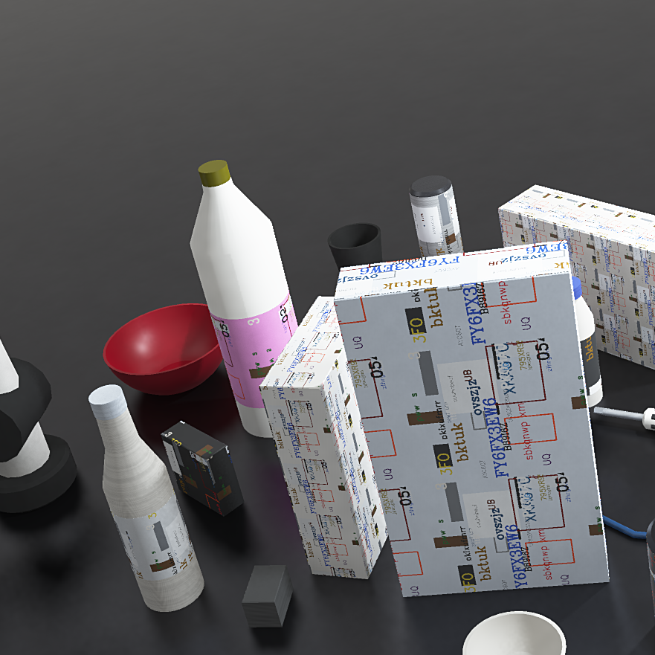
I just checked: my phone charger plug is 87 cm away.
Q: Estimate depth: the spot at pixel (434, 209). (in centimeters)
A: I'd estimate 160.8 cm.
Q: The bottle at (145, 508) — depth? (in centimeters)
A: 119.4 cm.
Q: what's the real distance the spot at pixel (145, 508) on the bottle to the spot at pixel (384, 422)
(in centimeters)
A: It's about 24.4 cm.
